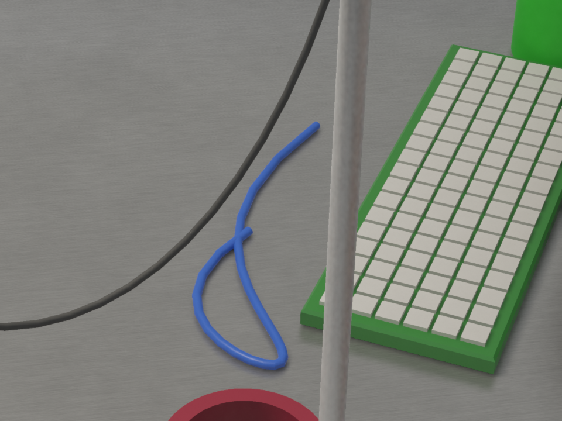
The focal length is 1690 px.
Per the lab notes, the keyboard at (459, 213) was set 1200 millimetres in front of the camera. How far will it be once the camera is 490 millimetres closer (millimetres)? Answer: 710
